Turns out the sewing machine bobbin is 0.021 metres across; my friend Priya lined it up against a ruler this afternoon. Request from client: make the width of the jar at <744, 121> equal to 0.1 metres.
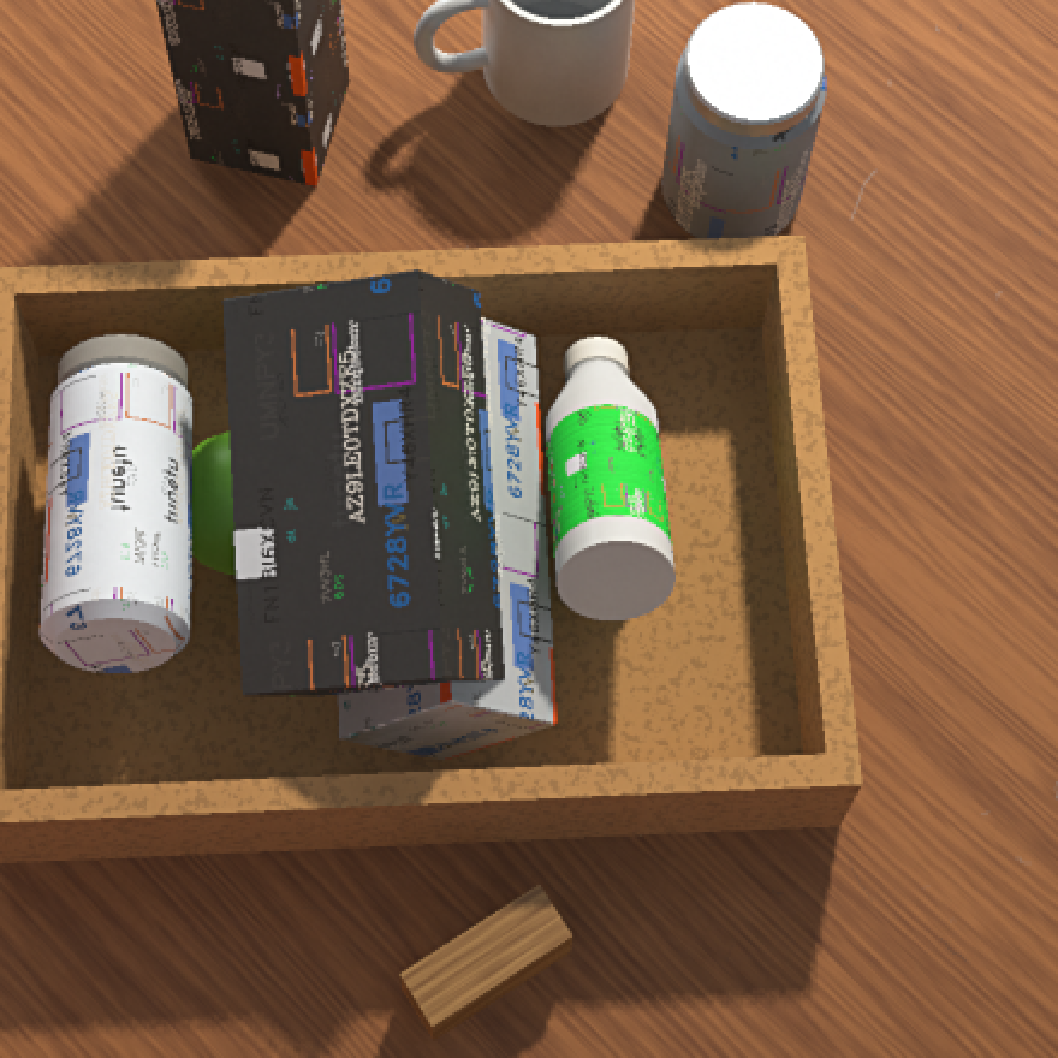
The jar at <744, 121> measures 0.07 metres across.
